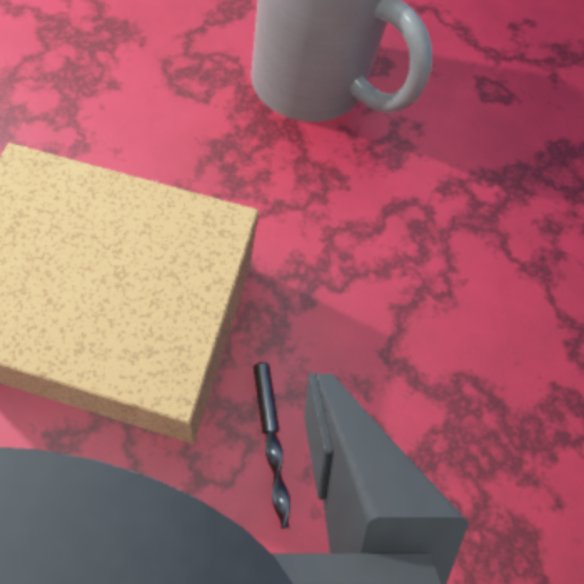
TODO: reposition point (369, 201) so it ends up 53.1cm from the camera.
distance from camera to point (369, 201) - 30.3cm
